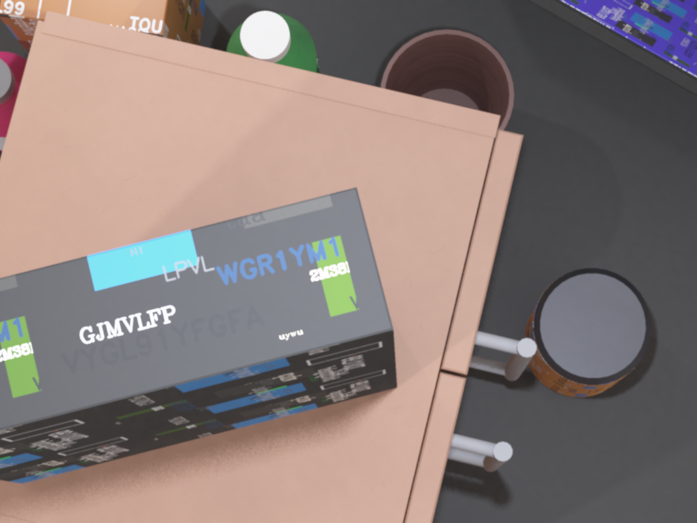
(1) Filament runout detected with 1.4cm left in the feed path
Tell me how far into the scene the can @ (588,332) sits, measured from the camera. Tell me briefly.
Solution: Maybe 121.2cm.
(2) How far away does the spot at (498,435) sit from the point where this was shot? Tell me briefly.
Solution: It's 131.4cm away.
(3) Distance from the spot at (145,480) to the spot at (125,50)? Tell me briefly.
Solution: Looks like 23.3cm.
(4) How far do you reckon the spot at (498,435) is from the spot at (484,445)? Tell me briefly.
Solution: About 22.4cm, straight-line.
